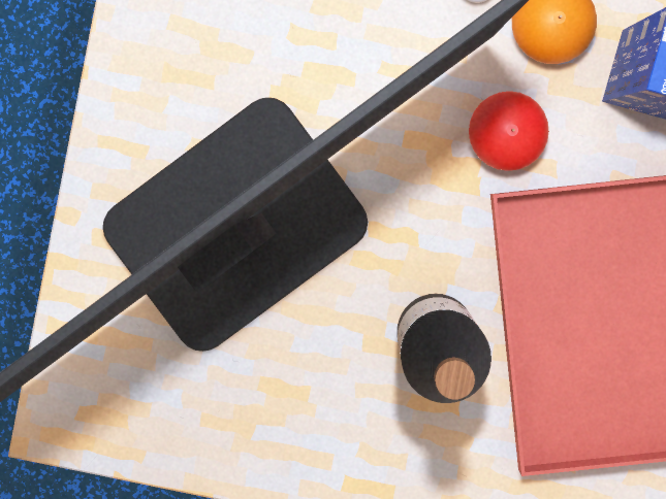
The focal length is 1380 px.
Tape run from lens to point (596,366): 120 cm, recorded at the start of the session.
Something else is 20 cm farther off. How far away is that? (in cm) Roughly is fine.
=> 140
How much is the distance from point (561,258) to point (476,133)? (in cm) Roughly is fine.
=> 14
